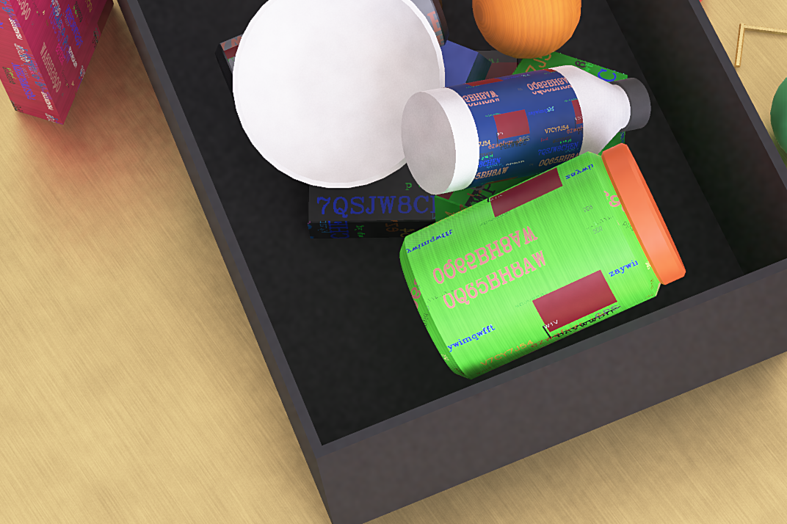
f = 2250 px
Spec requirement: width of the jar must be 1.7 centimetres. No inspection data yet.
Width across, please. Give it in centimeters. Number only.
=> 8.5
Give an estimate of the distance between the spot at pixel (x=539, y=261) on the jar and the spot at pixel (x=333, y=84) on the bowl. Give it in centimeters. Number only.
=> 19.8
